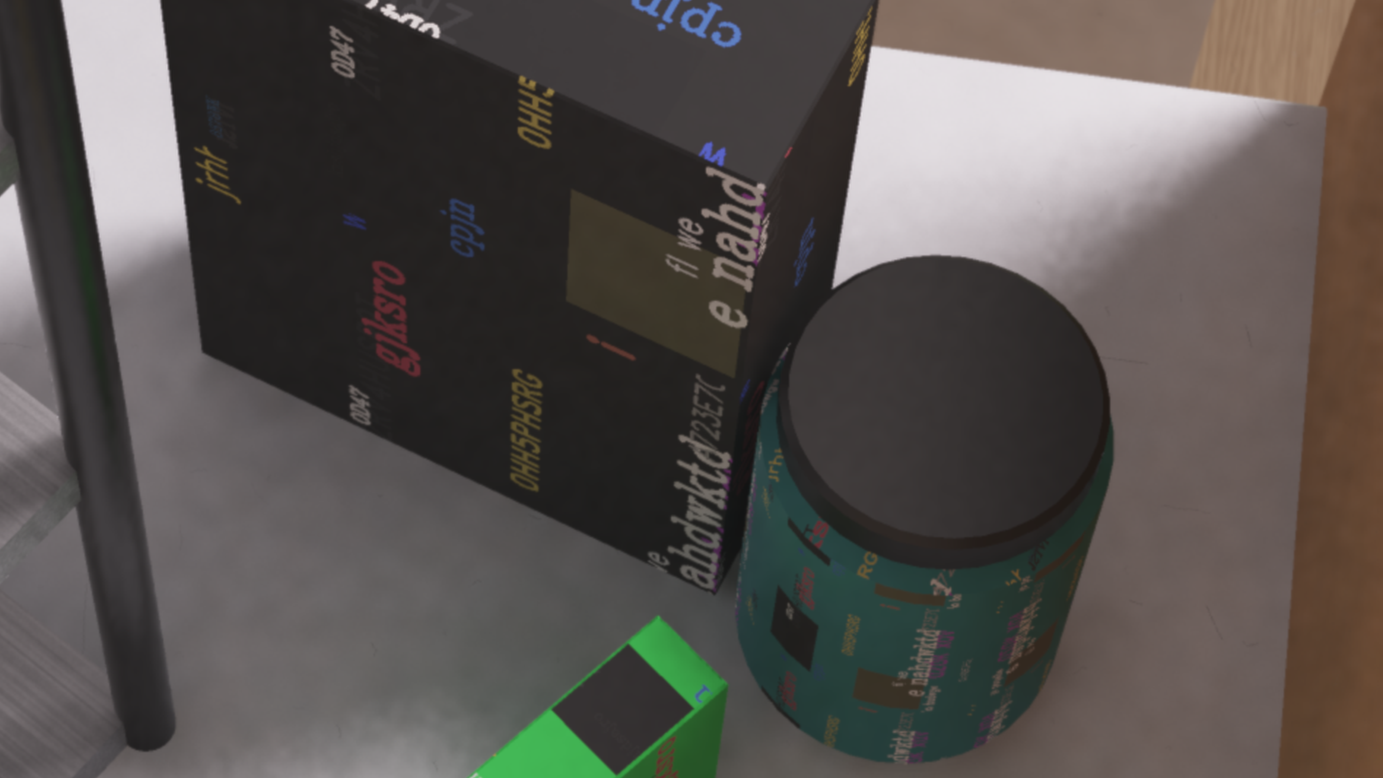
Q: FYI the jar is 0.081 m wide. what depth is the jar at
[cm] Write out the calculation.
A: Physical span: about 8.1 cm (as stated)
Opposite edges: (753, 472), (1089, 546)
Apparent span = sqrt((1089 - 753)^2 + (546 - 472)^2) = 344 px
Focal length: about 4220 px
Distance from the camera = focal length * physical span / apparent span = 4220 * 8.1 / 344 = 99.4 cm
